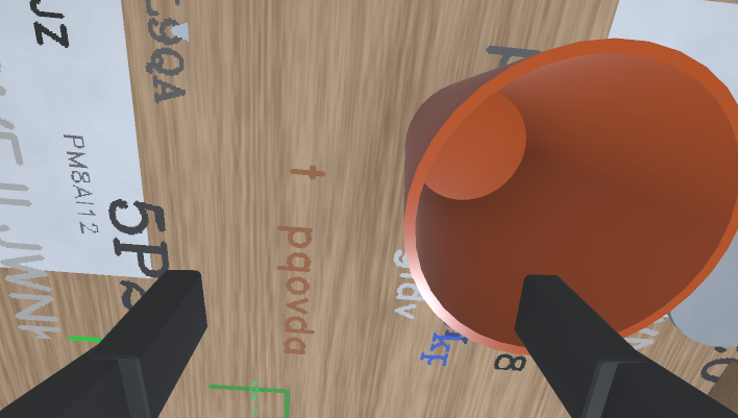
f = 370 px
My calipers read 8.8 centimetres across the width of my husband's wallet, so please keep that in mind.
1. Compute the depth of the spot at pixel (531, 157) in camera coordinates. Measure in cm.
That's 17.8 centimetres.
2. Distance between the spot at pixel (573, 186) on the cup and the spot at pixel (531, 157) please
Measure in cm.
About 3.1 centimetres.
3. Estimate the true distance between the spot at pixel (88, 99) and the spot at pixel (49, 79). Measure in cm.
It comes to 1.8 centimetres.
